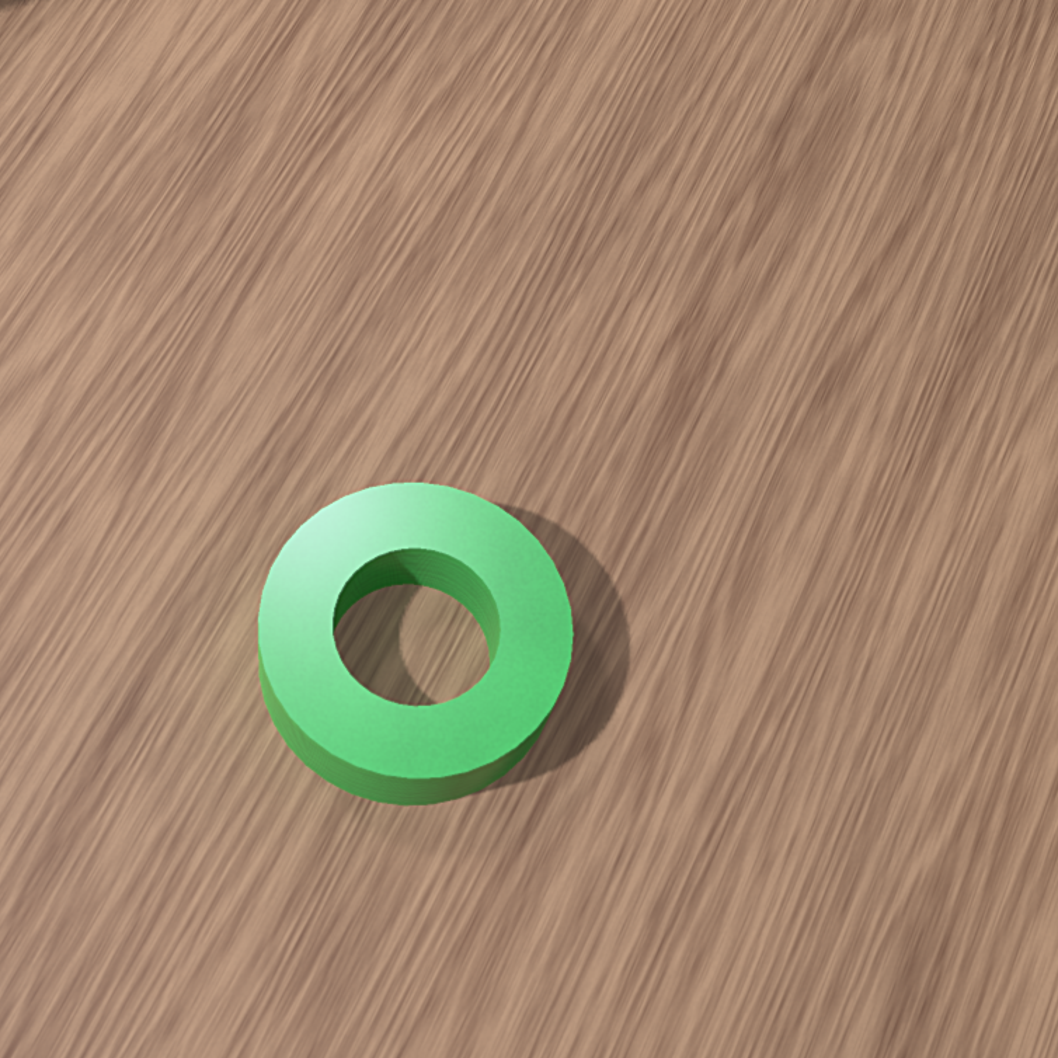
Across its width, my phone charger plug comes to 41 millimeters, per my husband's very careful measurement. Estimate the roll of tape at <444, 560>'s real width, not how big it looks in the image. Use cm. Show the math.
Distance: about 36.6 cm
Edge pixels: (258, 644), (571, 644)
Span in pixels = 571 - 258 = 313 px
Focal length: about 1940 px
Real span = distance * span in pixels / focal length = 36.6 * 313 / 1940 = 5.9 cm
